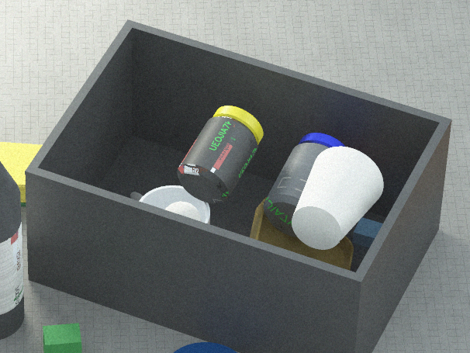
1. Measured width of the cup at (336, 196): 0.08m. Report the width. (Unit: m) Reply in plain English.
The physical width of the cup at (336, 196) comes out to 0.08m.
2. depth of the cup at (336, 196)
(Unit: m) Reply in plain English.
Measured from the camera, the cup at (336, 196) is 3.52m away.
